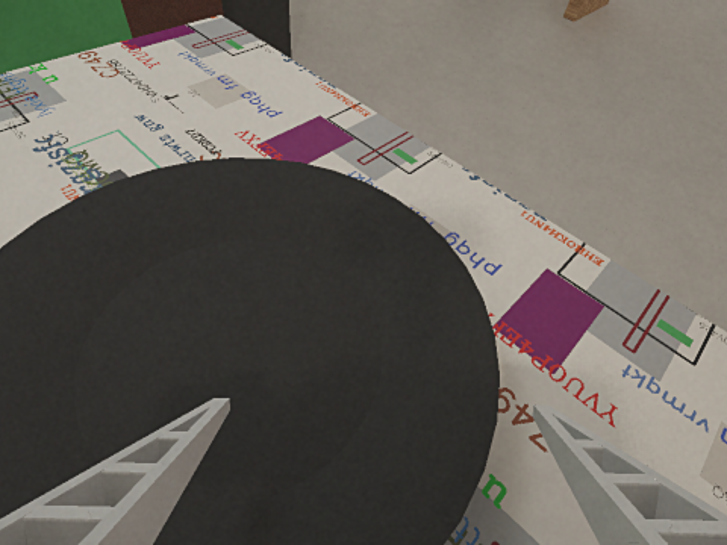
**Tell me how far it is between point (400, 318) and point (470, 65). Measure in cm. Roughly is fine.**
184

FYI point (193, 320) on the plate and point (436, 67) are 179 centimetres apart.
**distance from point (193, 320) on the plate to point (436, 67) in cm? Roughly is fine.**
179

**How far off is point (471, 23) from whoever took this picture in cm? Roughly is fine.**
203

